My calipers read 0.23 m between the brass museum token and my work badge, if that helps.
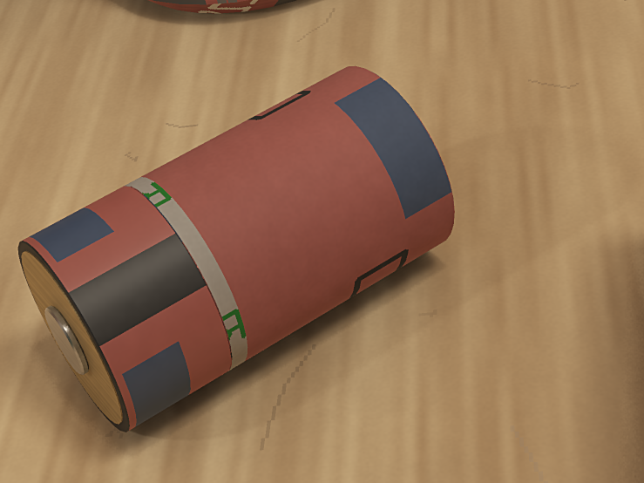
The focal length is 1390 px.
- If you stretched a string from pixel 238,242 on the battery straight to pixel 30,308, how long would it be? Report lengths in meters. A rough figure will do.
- approx 0.06 m
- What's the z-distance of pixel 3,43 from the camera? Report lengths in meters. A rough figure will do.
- Estimated at 0.32 m.
